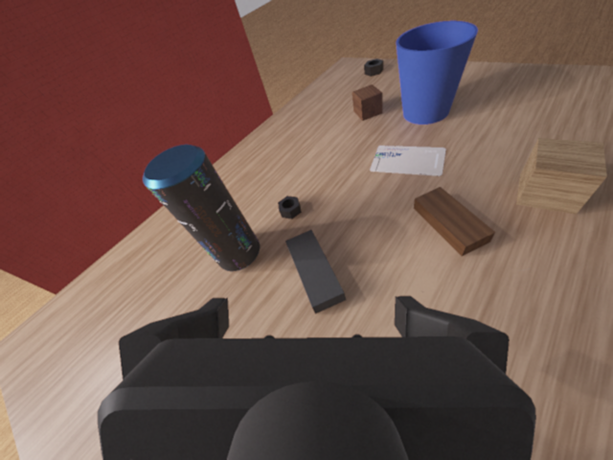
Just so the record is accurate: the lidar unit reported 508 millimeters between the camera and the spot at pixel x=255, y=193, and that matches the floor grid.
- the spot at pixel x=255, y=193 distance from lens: 508 millimeters
